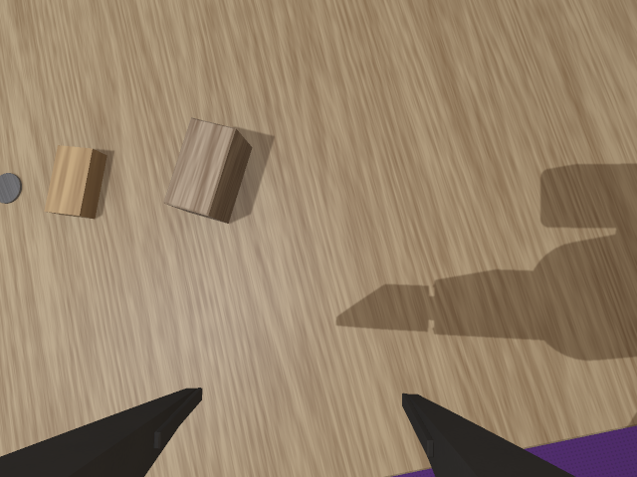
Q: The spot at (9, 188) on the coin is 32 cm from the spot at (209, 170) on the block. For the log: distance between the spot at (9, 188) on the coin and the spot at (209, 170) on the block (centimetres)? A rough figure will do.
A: 32 cm
